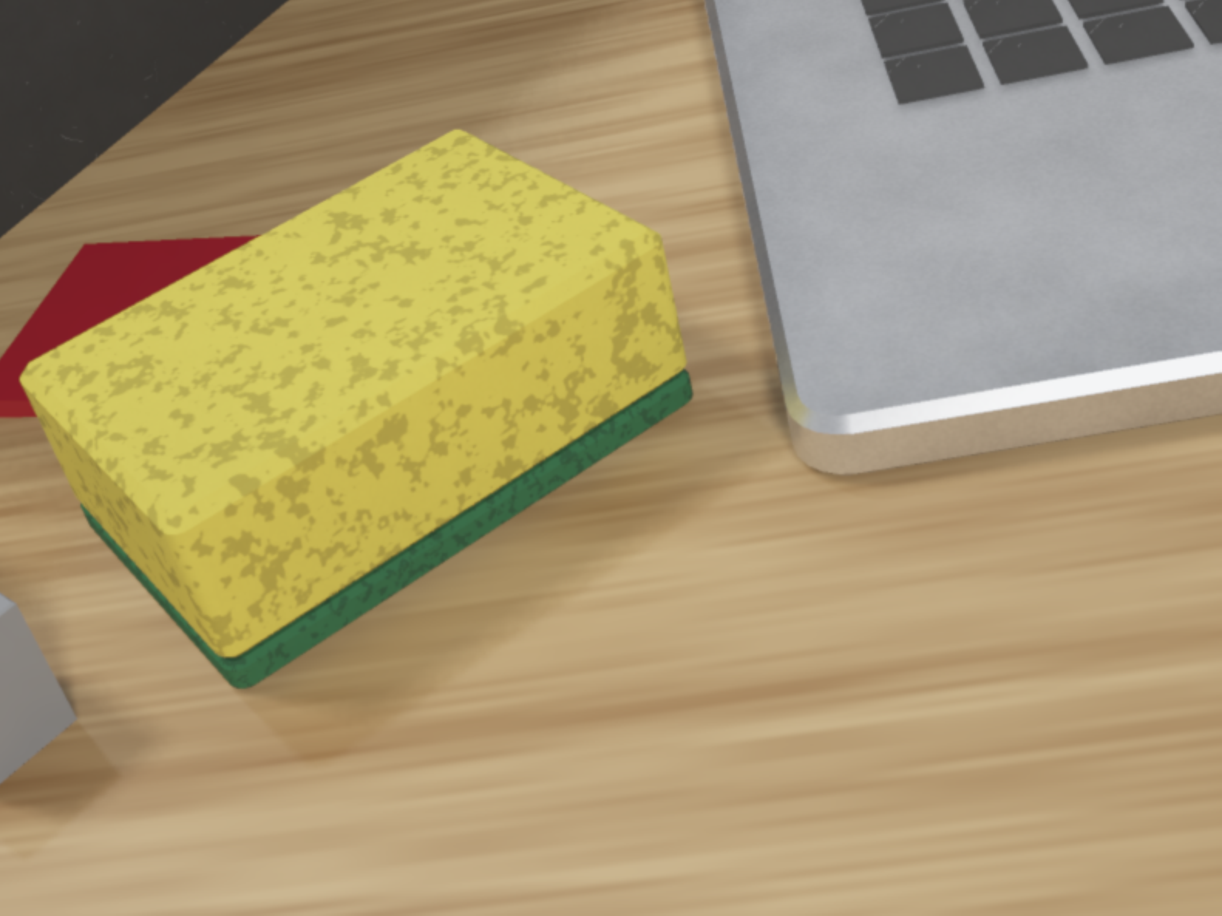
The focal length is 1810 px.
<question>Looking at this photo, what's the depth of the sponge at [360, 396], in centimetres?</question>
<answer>26.7 cm.</answer>
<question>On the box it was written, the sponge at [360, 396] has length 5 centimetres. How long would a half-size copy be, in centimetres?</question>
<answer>2.5 cm.</answer>
